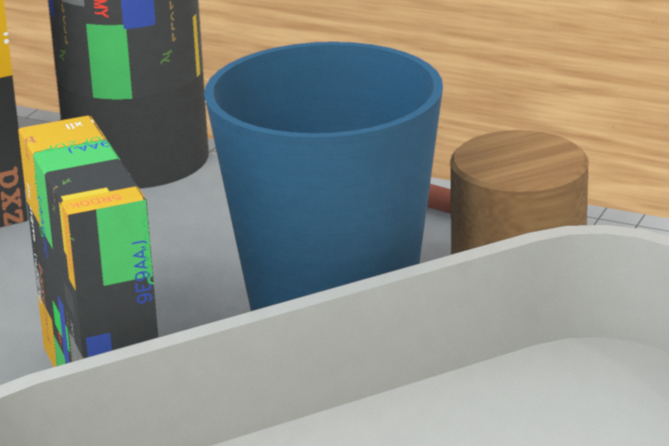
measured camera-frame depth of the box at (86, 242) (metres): 0.59
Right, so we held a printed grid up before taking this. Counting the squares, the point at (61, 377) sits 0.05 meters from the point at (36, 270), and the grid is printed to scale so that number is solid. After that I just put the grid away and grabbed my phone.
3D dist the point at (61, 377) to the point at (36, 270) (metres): 0.05
